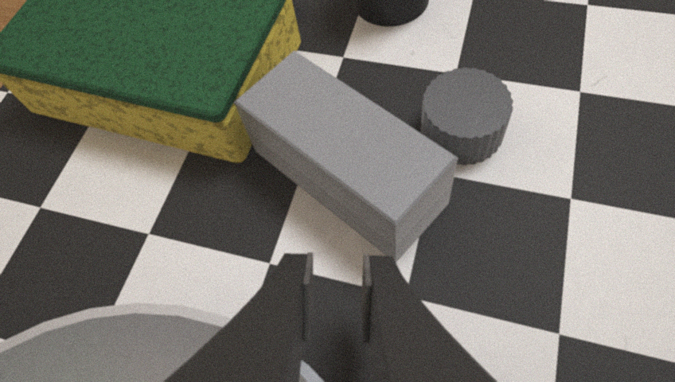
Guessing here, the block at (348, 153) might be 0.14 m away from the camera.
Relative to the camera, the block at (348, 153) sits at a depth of 0.16 m.
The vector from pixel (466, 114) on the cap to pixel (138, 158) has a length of 0.13 m.
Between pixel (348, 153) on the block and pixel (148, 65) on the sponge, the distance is 0.08 m.
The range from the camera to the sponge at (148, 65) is 0.18 m.
